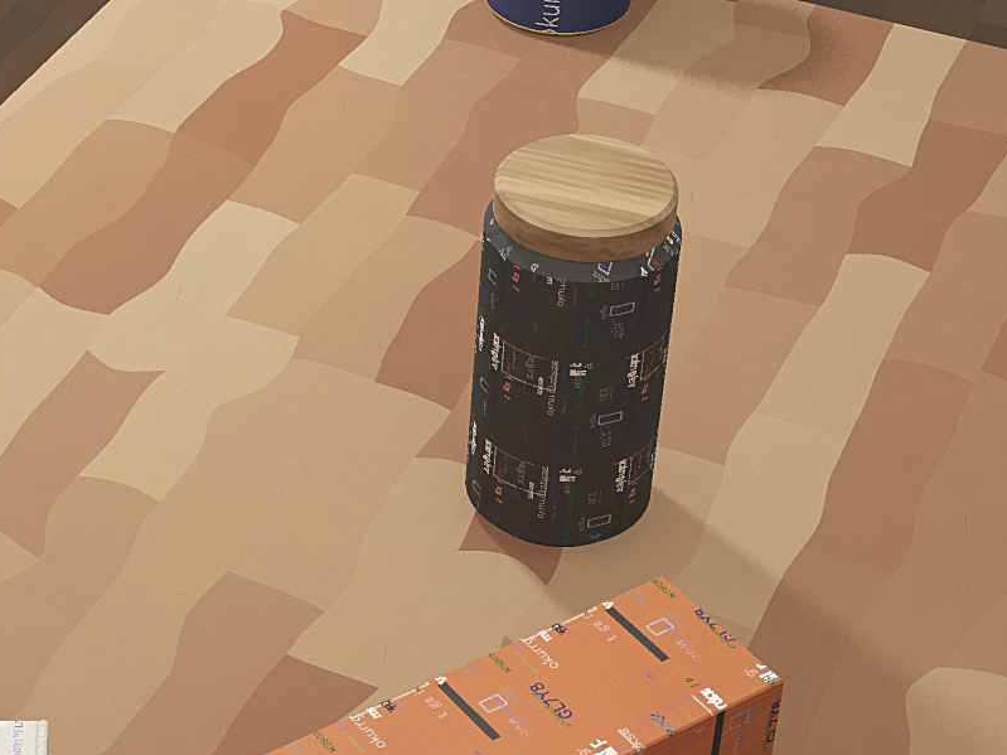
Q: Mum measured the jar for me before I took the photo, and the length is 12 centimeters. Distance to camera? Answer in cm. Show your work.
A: True span = 12.0 cm (your figure)
Opposite edges: (560, 545), (589, 135)
Apparent span = sqrt((589 - 560)**2 + (545 - 135)**2) = 411 px
Focal length ~ 2950 px
Distance = focal length * true span / apparent span = 2950 * 12.0 / 411 = 86.1 cm
